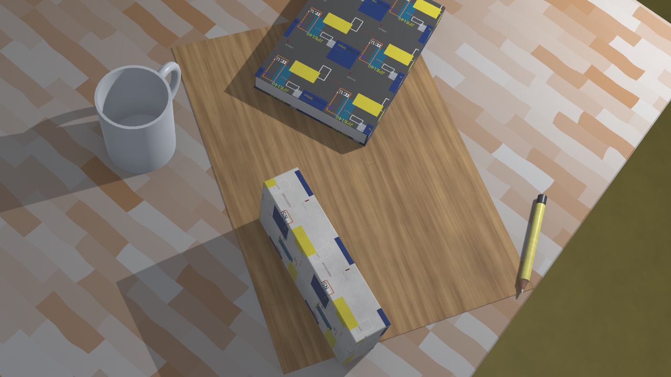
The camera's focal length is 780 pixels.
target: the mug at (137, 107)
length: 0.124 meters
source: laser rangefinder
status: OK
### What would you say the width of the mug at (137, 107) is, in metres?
0.078

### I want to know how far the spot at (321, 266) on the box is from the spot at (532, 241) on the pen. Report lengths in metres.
0.285

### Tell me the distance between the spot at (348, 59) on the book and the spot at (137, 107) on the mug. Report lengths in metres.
0.263

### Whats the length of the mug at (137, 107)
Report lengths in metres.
0.124

